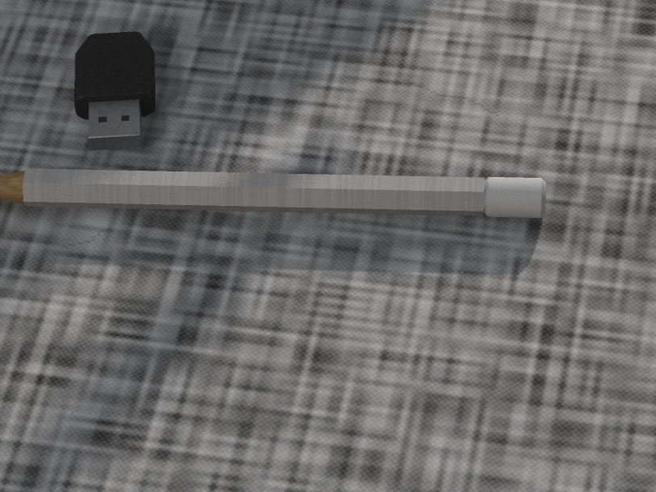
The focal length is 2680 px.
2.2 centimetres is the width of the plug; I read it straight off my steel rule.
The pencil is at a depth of 70.5 centimetres.
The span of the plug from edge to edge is 2.2 centimetres.
